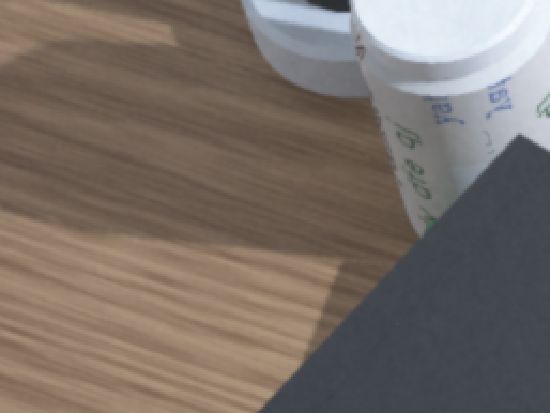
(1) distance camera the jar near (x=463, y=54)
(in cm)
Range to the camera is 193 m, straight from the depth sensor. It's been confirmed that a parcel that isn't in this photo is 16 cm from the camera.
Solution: It looks closer to 193 cm, so I'd double-check that 193 m.
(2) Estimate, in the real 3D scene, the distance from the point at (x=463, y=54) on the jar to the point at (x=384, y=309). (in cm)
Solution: ~29 cm
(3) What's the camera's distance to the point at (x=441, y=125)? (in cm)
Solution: ~196 cm
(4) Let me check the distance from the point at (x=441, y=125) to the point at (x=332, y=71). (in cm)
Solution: ~14 cm
